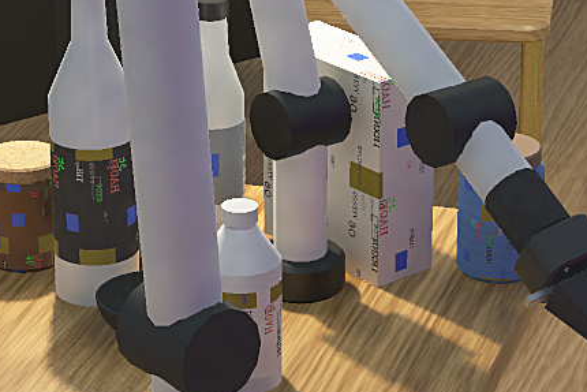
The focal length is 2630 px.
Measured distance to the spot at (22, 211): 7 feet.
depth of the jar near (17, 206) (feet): 7
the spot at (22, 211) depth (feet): 7
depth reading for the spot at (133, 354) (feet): 6
